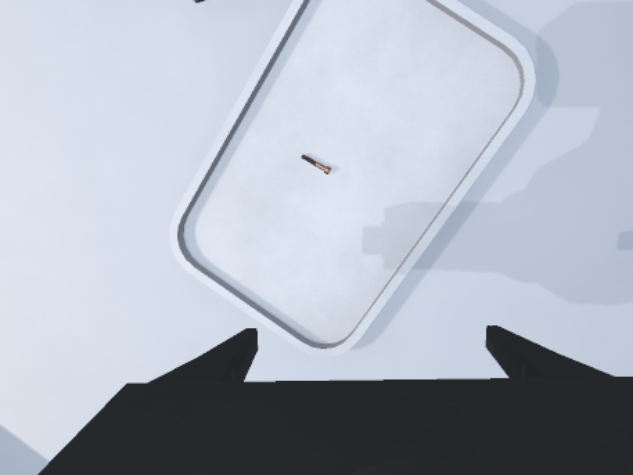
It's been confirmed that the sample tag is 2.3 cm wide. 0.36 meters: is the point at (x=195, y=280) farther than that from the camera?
no

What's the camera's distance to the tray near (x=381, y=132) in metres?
0.22

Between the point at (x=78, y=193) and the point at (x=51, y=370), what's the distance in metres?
0.14

